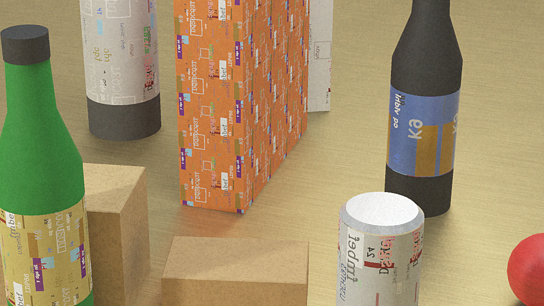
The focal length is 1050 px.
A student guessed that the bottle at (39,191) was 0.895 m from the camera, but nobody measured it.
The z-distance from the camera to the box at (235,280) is 0.753 m.
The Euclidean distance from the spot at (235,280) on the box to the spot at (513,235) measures 0.274 m.
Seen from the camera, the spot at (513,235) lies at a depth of 0.896 m.
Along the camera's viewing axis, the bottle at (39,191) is 0.675 m out.
